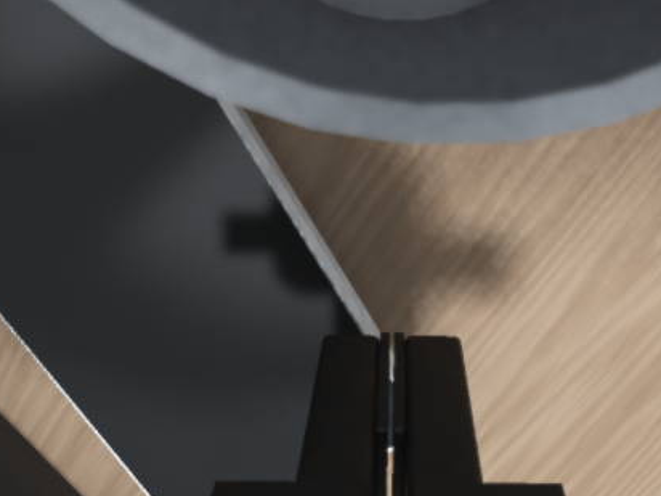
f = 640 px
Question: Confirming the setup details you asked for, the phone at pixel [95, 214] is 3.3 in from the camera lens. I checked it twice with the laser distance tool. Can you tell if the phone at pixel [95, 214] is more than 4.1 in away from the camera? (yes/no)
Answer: No.

